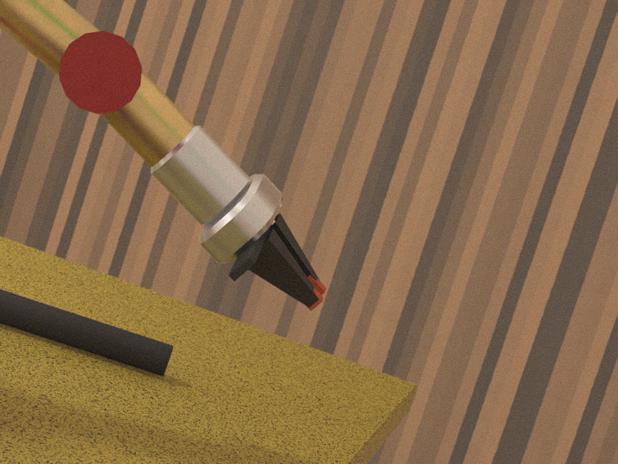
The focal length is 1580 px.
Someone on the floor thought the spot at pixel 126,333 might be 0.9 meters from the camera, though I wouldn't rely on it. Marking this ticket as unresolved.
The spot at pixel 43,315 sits 1.217 meters from the camera.
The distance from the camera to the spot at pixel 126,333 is 1.224 meters.
